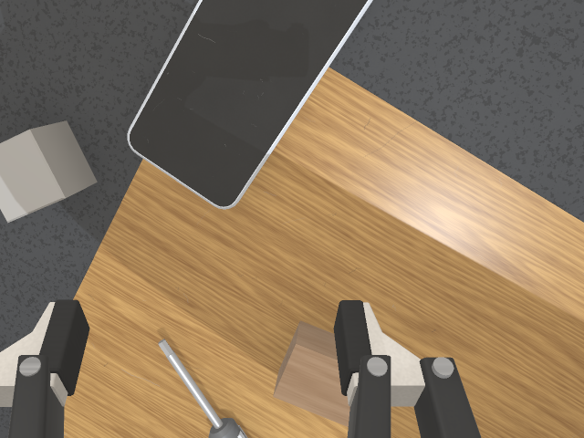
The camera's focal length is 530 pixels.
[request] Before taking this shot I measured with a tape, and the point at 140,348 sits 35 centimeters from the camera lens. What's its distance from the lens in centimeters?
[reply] 35 centimeters
